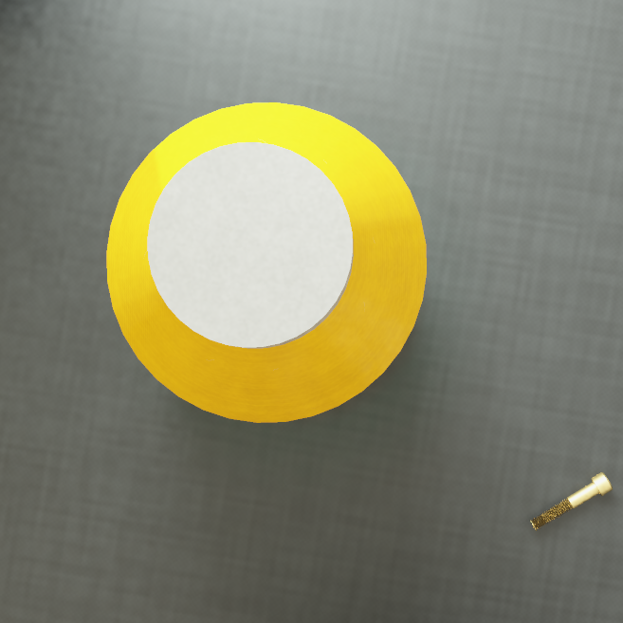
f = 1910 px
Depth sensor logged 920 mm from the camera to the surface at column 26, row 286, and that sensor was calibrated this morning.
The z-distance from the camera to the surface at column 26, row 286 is 920 mm.
